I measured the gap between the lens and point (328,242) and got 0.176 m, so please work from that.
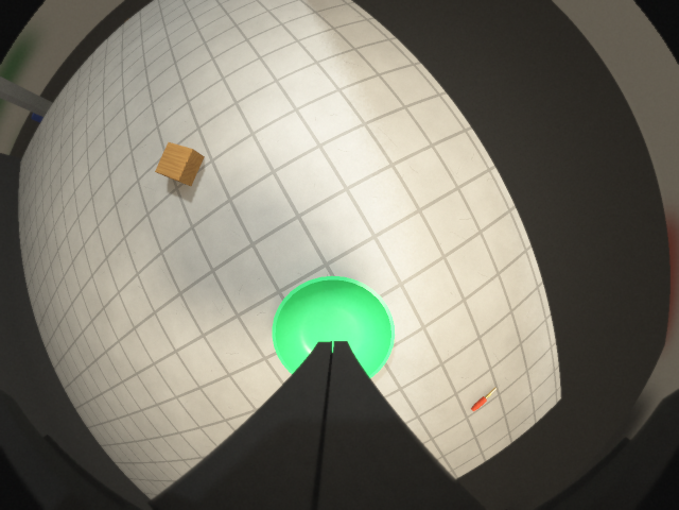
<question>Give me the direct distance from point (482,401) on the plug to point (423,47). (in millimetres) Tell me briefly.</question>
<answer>The vector from point (482,401) on the plug to point (423,47) has a length of 1359 mm.</answer>
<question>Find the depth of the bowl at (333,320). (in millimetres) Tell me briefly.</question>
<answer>In camera coordinates, the bowl at (333,320) has a depth of 174 mm.</answer>
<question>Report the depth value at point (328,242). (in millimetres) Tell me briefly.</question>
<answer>Point (328,242) has a depth from the camera of 176 mm.</answer>
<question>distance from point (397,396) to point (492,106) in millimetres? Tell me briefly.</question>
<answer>Point (397,396) and point (492,106) are 1258 mm apart.</answer>
